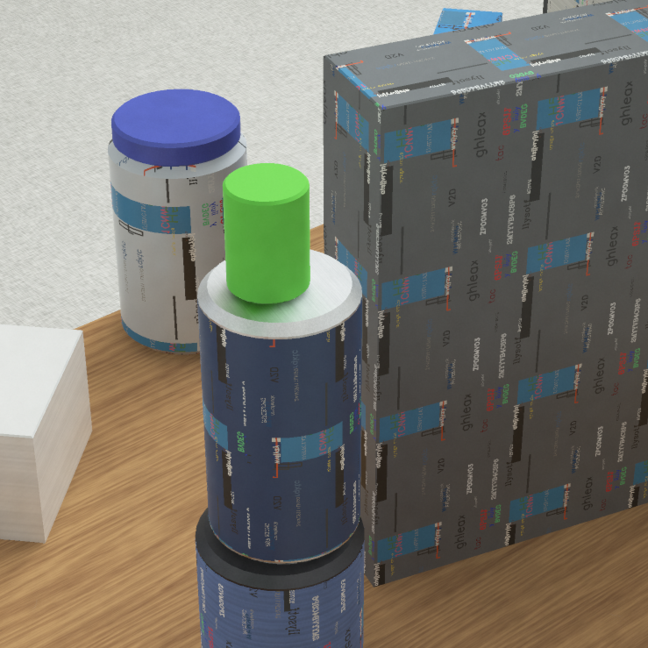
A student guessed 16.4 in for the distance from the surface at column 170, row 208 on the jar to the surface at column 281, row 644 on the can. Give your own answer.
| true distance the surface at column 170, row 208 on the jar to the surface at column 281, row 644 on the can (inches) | 13.2 |
